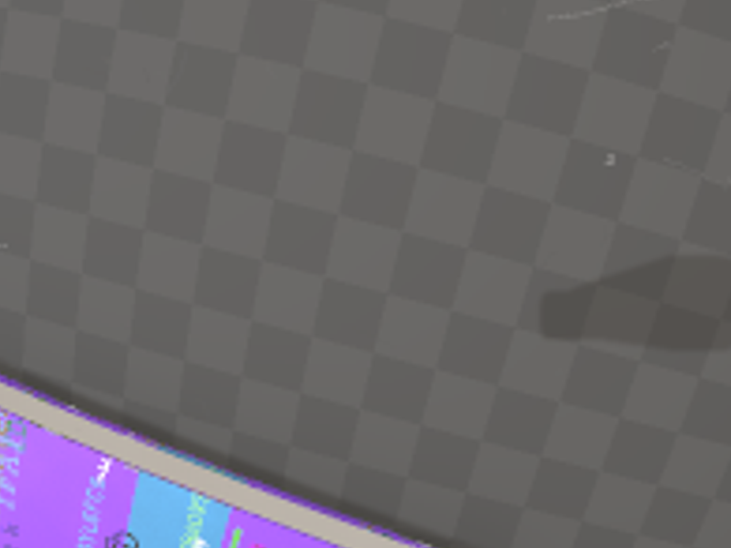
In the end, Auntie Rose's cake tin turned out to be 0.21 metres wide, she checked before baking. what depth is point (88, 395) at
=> Approximately 0.229 metres.
